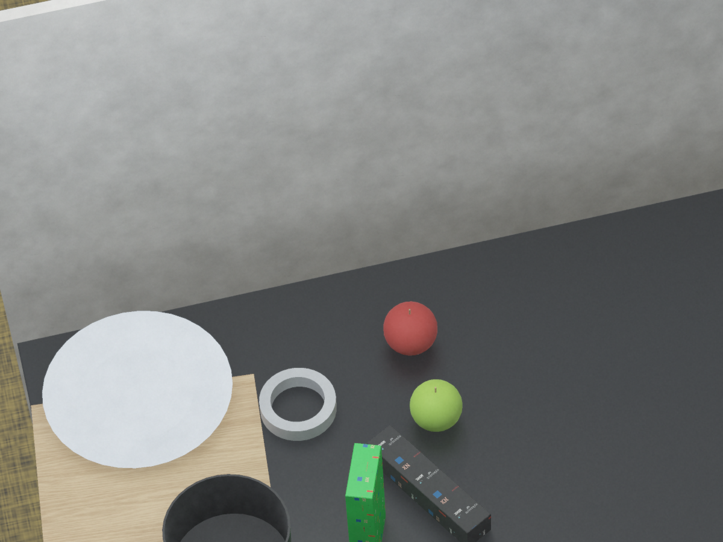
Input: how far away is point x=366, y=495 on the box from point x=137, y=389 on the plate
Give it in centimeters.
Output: 47
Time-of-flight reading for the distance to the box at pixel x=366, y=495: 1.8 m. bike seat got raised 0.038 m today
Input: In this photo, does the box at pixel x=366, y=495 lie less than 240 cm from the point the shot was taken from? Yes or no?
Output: Yes.
